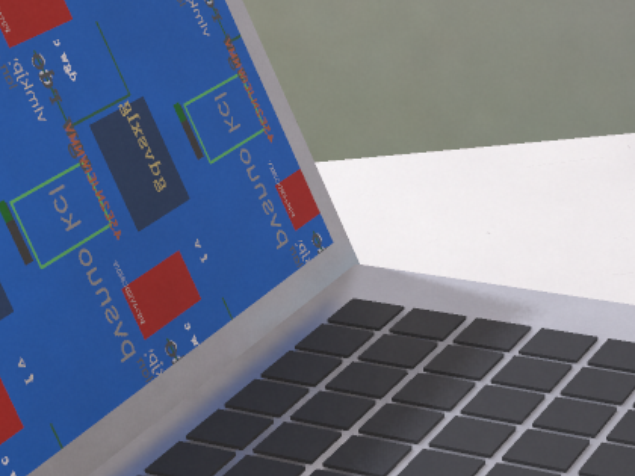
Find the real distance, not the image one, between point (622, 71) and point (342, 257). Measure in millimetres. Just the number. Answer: 2437
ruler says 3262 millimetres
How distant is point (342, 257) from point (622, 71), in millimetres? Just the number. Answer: 3262
